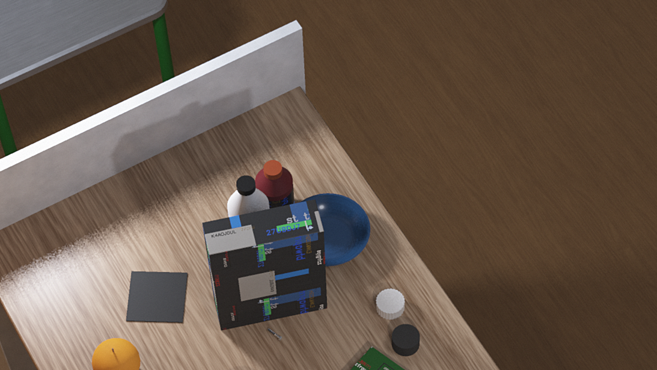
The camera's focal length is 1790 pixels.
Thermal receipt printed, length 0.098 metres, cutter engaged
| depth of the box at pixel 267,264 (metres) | 2.74 |
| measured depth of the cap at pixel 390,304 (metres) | 2.87 |
